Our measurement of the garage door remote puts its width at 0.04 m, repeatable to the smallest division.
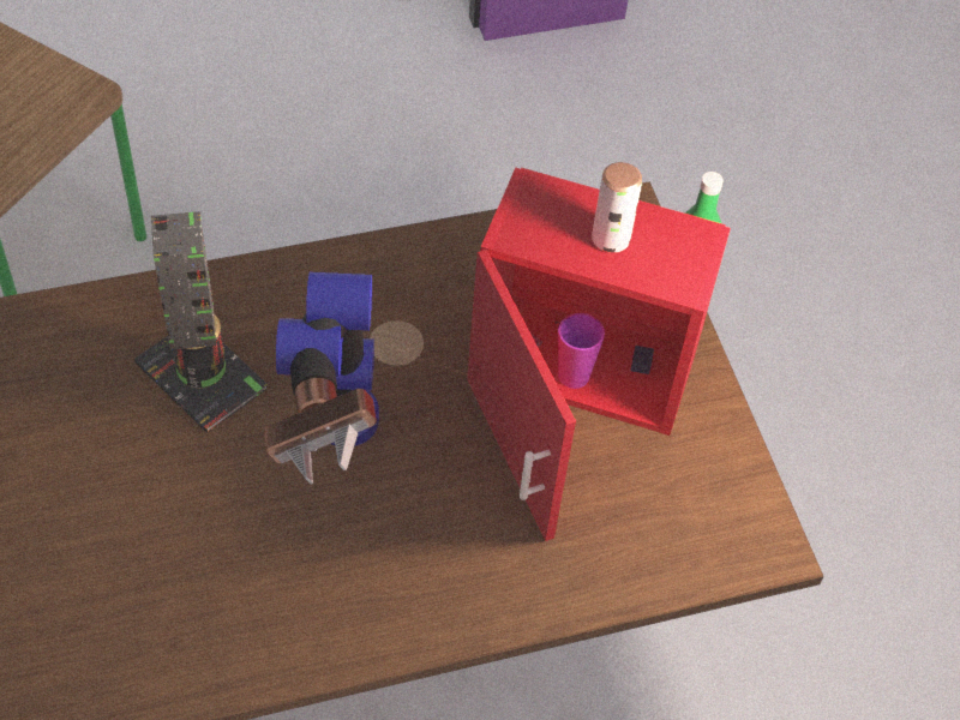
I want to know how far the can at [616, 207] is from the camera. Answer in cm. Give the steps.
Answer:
True size ≈ 4.9 cm
Edges: (598, 203), (635, 211)
Size in the image = √((635 − 598)² + (211 − 203)²) = 38 px
Focal length ≈ 1590 px
Depth = focal length × true size / size in the image = 1590 × 4.9 / 38 = 205.0 cm
